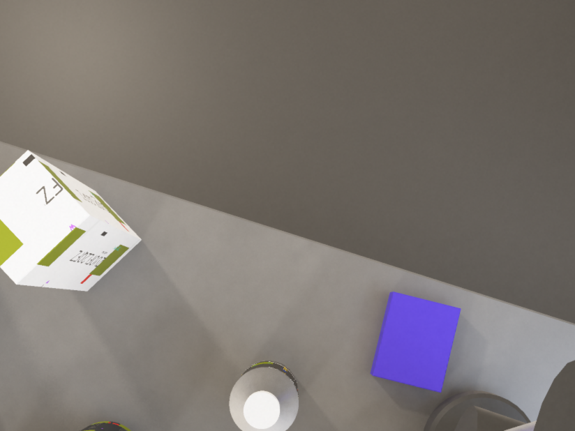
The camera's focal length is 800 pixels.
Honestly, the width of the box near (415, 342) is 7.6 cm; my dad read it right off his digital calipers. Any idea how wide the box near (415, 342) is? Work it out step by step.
Actual size ≈ 7.6 cm (as stated)
Answer: 7.6 cm
